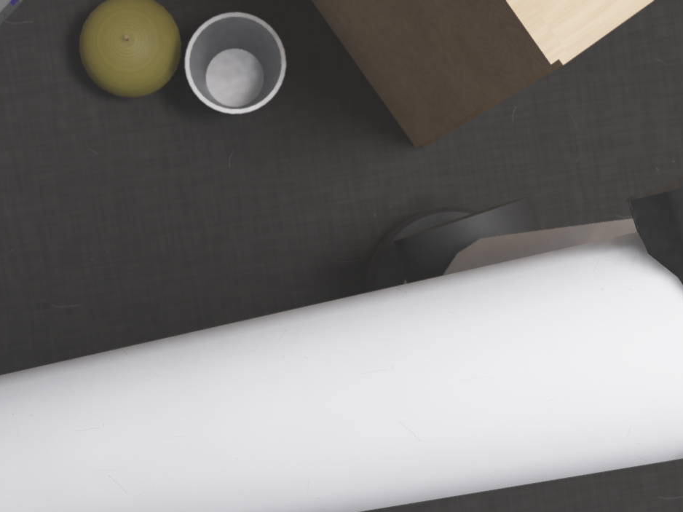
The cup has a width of 74 millimetres.
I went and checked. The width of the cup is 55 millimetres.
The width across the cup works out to 55 millimetres.
